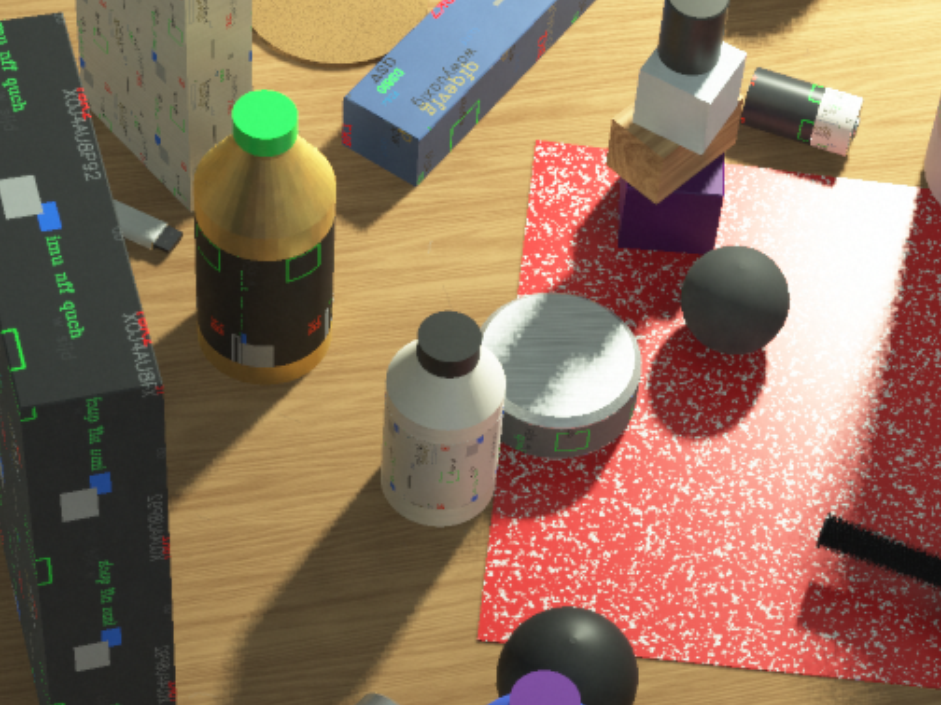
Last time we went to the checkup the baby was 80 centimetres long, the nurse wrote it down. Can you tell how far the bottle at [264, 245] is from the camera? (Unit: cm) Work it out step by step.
Actual size ≈ 6.5 cm
Edges: (195, 236), (333, 236)
Size in the image = 333 − 195 = 138 px
Focal length ≈ 3190 px
Depth = focal length × actual size ÷ size in the image = 3190 × 6.5 ÷ 138 = 150.3 cm
